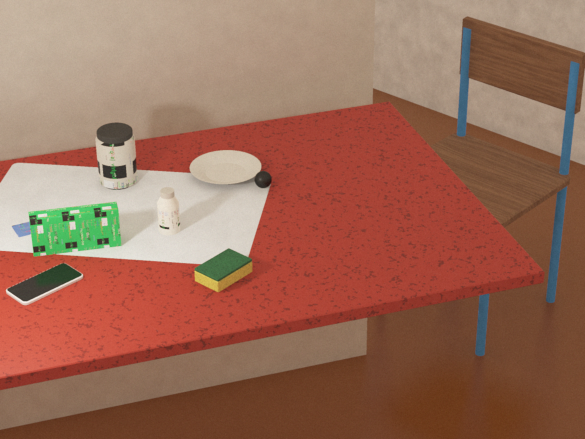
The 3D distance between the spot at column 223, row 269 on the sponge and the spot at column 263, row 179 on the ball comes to 0.39 m.
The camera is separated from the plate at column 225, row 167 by 3.22 m.
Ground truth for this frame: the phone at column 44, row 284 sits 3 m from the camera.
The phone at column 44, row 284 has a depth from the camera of 3 m.
